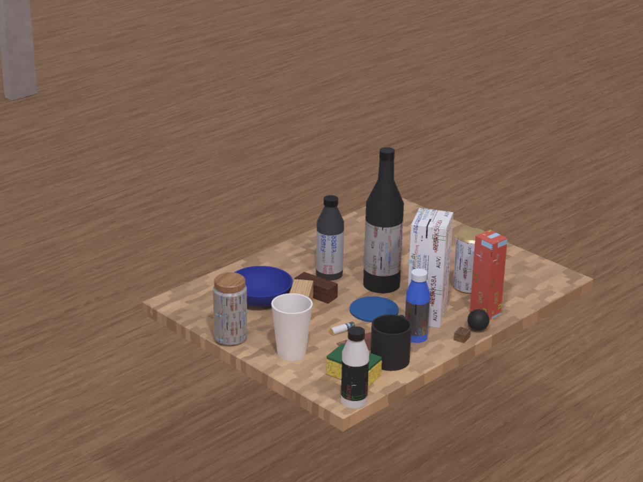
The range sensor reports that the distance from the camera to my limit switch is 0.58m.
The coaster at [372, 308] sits 2.75m from the camera.
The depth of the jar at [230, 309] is 2.58m.
